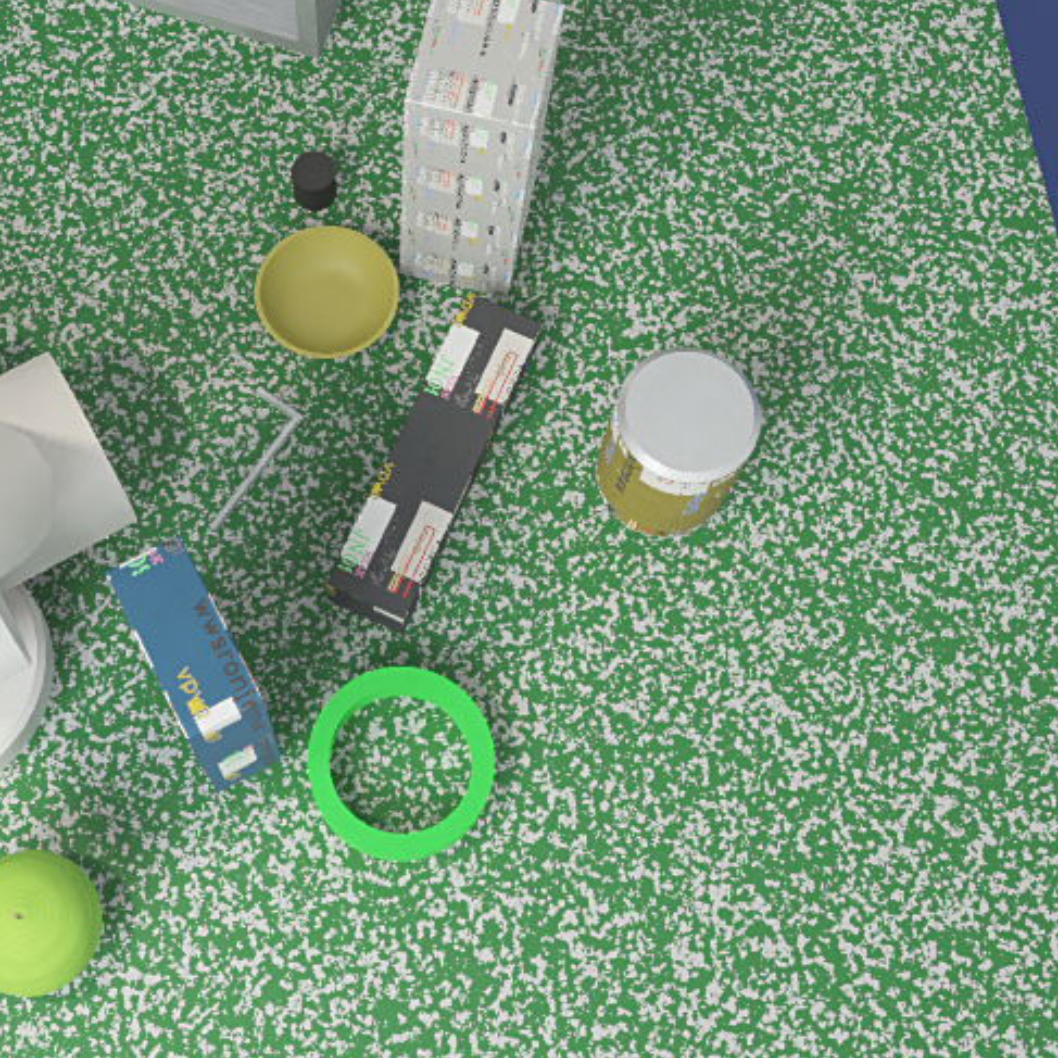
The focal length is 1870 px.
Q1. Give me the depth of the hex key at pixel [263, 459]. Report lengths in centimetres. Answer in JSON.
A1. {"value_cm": 105.8}

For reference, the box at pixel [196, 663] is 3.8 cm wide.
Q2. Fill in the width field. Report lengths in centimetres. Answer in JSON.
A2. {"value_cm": 3.8}

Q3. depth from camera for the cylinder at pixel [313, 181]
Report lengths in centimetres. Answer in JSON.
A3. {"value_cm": 109.5}

